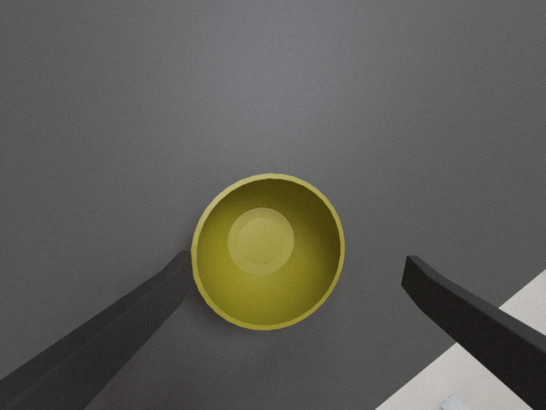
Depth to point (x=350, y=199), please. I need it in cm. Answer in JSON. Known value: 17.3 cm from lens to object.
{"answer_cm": 17.3}
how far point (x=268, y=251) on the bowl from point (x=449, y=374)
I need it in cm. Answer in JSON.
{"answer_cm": 126.4}
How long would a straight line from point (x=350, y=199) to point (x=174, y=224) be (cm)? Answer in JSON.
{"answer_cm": 11.5}
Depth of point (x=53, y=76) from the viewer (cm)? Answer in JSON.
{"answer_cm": 12.9}
